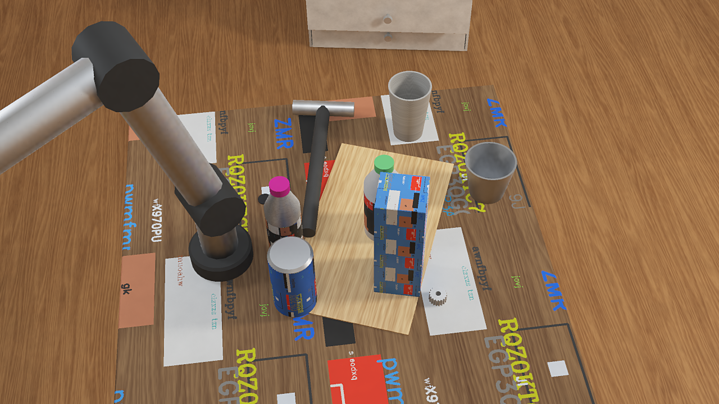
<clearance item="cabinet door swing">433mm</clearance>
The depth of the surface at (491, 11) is 3107mm.
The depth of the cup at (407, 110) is 1509mm.
